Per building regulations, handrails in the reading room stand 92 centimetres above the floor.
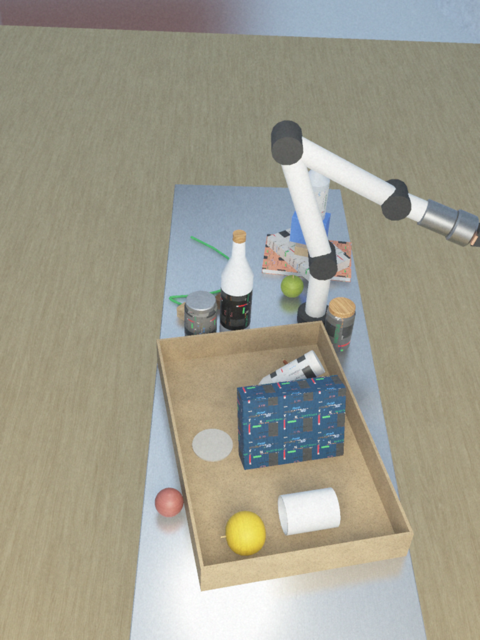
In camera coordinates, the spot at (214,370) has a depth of 184 centimetres.
